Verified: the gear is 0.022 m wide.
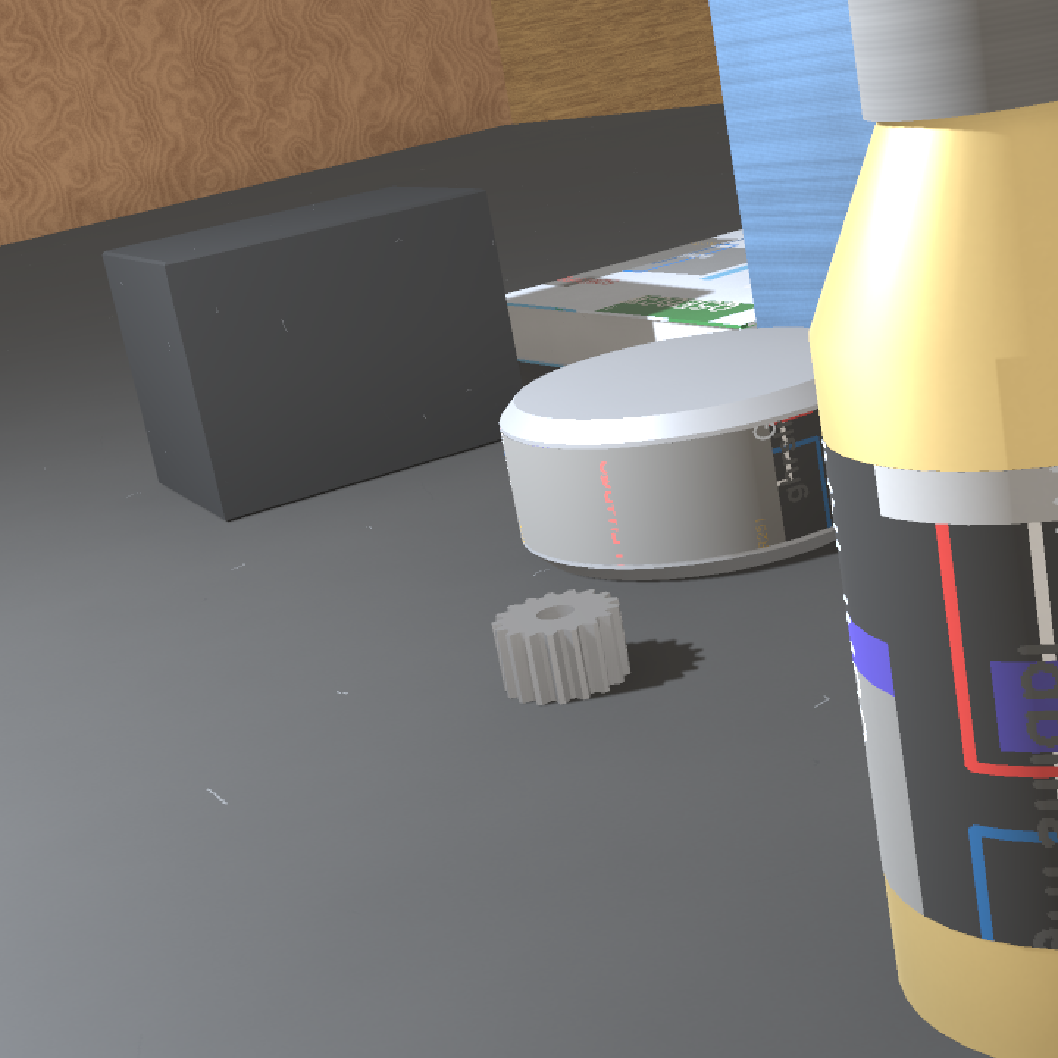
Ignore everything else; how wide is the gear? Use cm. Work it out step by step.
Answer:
Physical size ≈ 2.2 cm (your figure)
Answer: 2.2 cm
